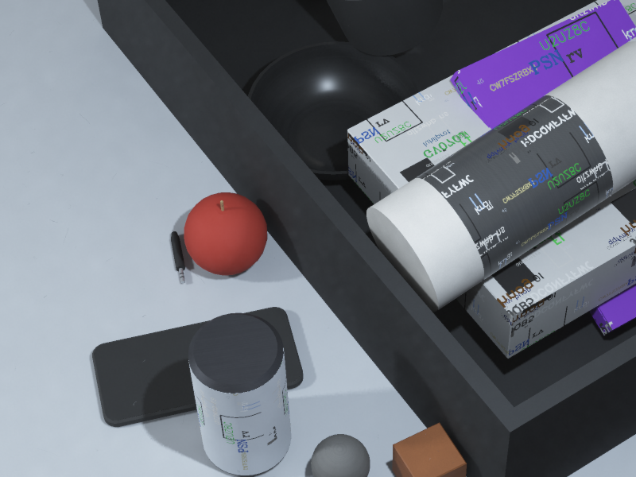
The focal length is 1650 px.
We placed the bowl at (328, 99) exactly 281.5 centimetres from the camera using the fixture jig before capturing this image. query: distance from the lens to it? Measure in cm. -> 281.5 centimetres.
